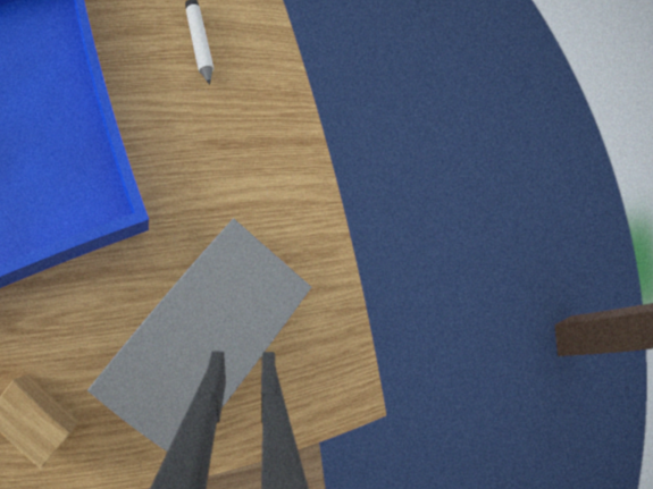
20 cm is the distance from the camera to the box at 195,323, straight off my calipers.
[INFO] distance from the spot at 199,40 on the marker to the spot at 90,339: 26 cm.
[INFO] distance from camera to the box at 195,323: 20 cm.
